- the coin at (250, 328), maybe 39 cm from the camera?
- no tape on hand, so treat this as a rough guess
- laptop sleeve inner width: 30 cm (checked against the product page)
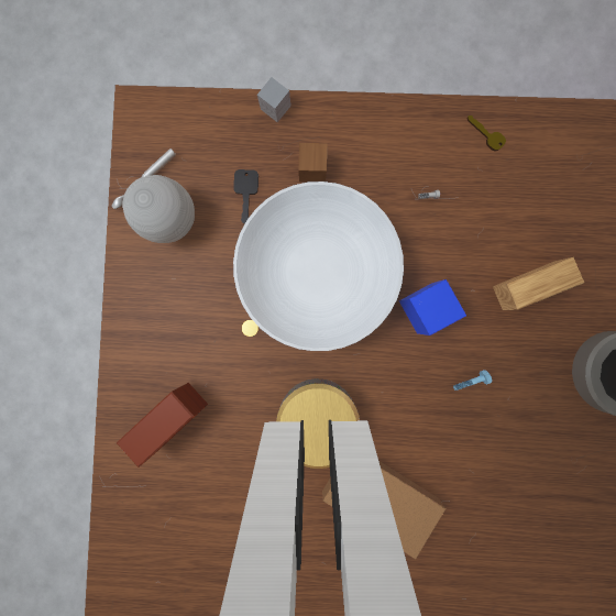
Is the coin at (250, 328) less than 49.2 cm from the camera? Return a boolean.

True

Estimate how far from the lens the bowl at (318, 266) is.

35.3 cm

